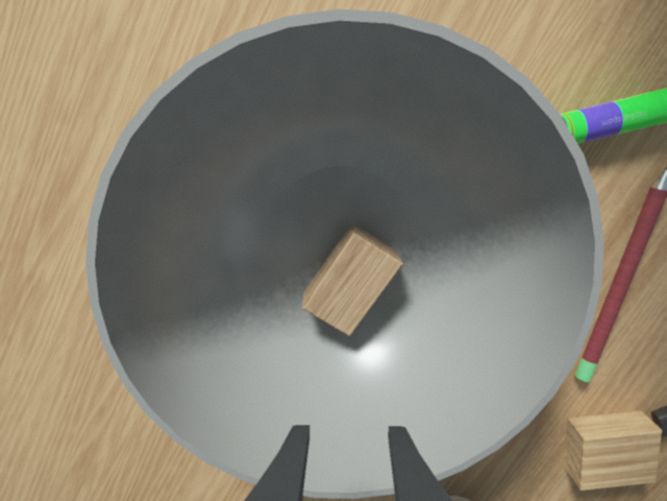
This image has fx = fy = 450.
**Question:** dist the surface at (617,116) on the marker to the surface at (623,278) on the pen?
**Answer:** Somewhere around 83 millimetres.

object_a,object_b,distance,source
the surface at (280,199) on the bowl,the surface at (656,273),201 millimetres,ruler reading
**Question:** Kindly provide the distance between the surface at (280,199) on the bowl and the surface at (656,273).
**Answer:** It comes to 201 millimetres.

